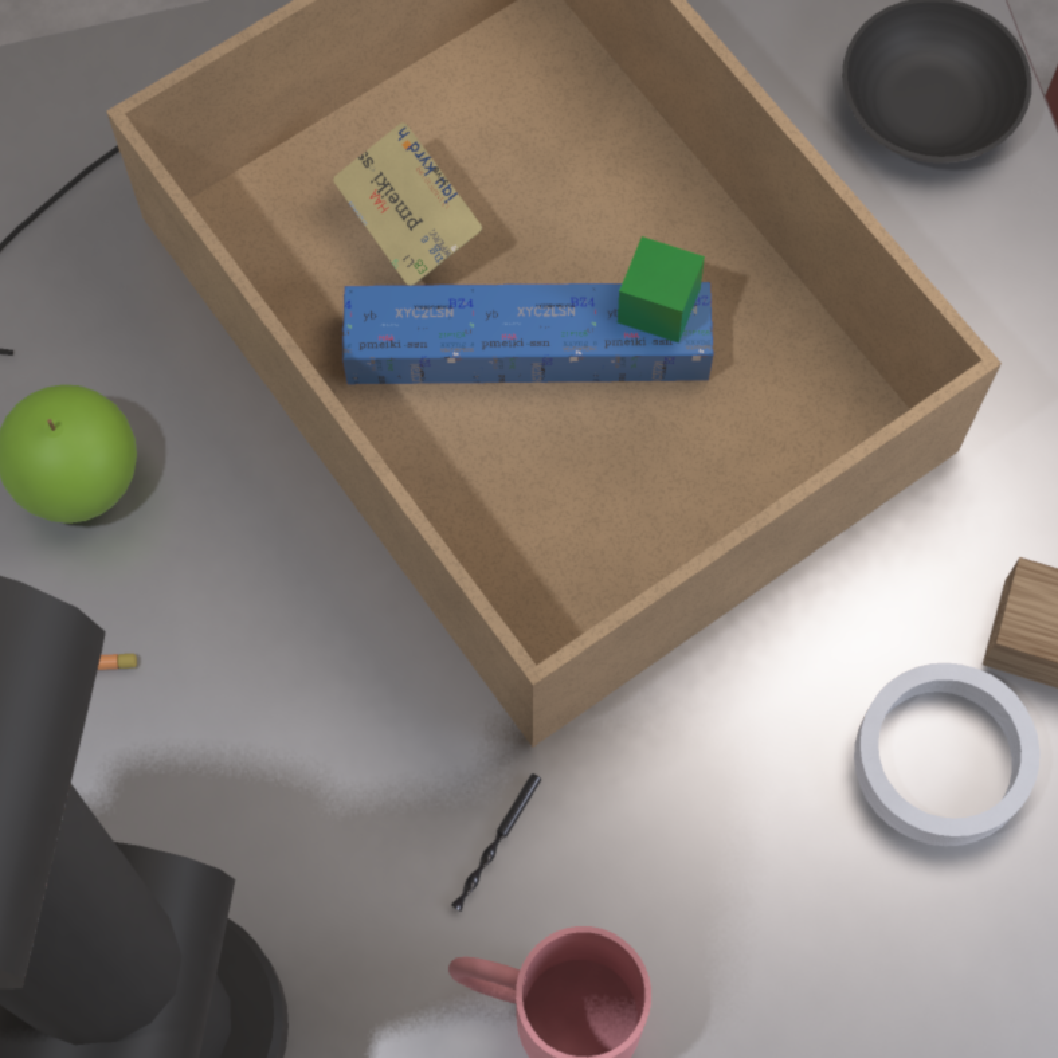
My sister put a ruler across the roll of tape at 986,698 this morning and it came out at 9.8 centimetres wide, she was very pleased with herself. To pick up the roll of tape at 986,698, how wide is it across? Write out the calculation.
True size = 9.8 cm (given)
There's nothing to calculate: the width is 9.8 cm.
